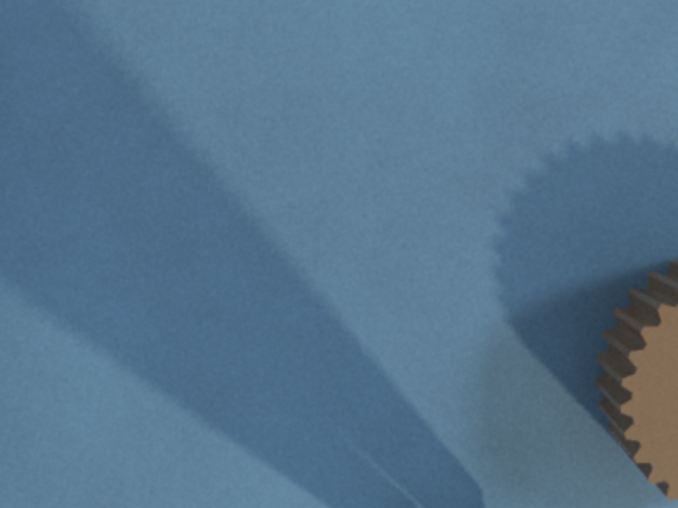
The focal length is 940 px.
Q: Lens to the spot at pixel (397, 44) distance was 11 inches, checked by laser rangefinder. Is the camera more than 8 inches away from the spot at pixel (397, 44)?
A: yes
